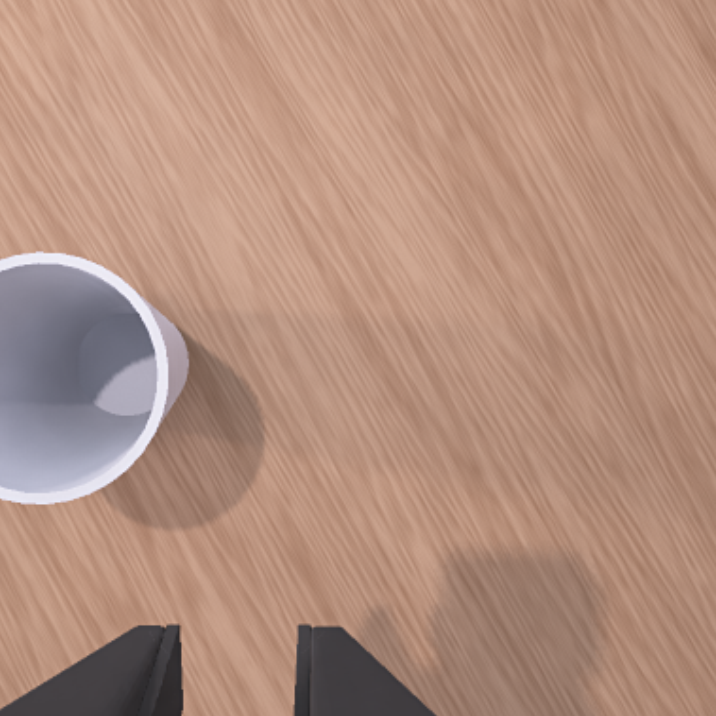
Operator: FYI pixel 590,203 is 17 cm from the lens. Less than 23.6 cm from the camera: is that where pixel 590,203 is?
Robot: Yep
